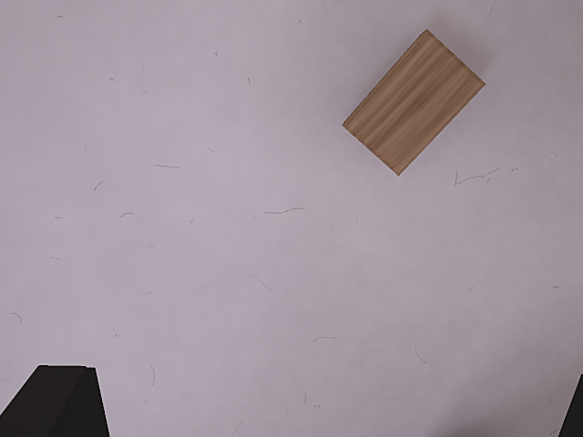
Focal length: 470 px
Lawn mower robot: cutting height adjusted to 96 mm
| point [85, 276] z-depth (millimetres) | 219 |
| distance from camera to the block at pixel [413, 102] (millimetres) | 163 |
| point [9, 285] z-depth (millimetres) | 225 |
